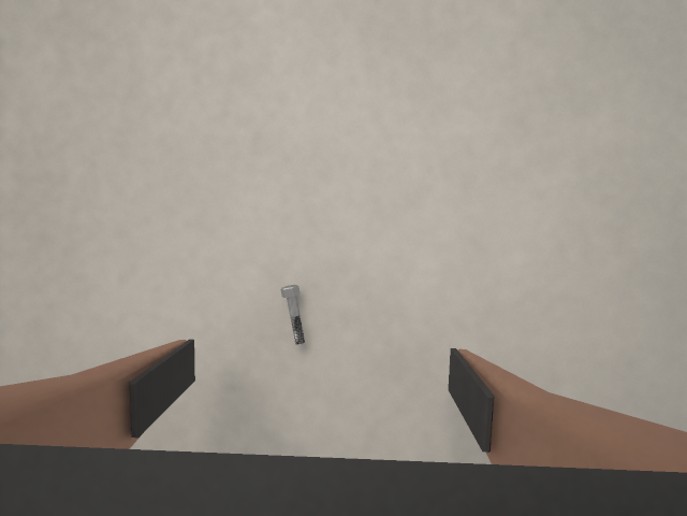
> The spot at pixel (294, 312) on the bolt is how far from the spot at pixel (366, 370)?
38 millimeters.
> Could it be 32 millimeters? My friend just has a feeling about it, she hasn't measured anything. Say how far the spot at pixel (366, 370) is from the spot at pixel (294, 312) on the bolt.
38 millimeters.
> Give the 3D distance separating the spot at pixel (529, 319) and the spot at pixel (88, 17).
203 millimeters.
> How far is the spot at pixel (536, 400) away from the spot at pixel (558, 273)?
83 millimeters.
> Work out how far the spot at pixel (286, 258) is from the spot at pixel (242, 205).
26 millimeters.
